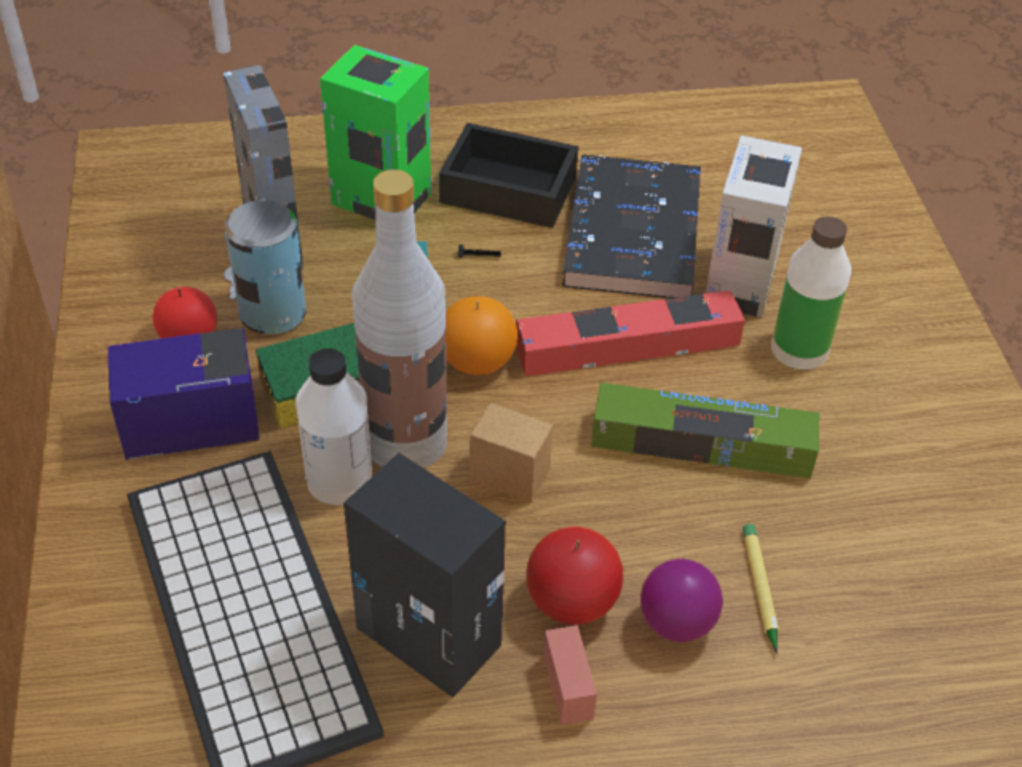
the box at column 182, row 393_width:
120 mm
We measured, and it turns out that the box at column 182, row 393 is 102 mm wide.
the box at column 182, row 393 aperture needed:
102 mm
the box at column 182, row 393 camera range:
1024 mm
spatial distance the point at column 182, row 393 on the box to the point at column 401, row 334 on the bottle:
186 mm
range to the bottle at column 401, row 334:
952 mm
